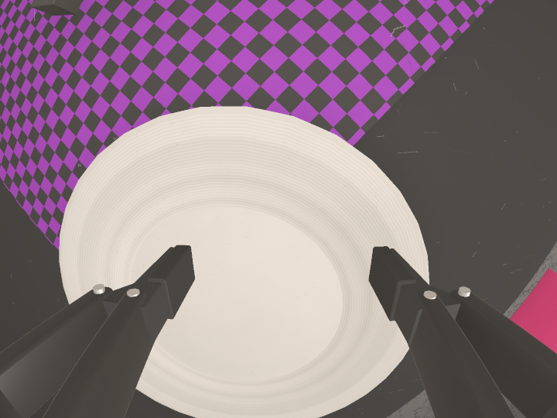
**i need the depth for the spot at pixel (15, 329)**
Close to 0.21m.

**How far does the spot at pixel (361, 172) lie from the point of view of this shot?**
0.13m, roughly.

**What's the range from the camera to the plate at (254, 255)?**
Looks like 0.16m.

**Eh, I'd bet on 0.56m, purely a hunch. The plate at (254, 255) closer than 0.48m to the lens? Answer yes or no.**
yes

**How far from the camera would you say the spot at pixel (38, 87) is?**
Maybe 0.14m.

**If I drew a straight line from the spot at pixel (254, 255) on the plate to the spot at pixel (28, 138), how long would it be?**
About 0.19m, straight-line.

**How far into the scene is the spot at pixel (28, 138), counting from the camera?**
Somewhere near 0.15m.

